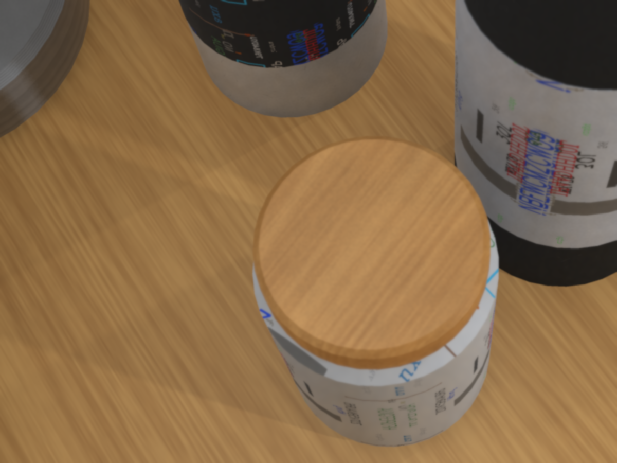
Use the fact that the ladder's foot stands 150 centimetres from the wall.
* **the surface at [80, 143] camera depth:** 47 centimetres
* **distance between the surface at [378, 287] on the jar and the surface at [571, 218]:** 8 centimetres
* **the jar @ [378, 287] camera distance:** 32 centimetres
